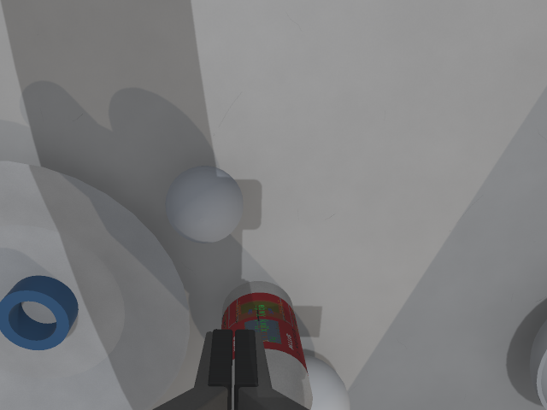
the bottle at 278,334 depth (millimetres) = 256
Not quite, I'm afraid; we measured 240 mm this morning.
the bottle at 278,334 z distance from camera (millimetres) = 240
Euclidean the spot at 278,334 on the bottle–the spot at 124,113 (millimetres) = 152
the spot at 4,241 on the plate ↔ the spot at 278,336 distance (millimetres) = 180
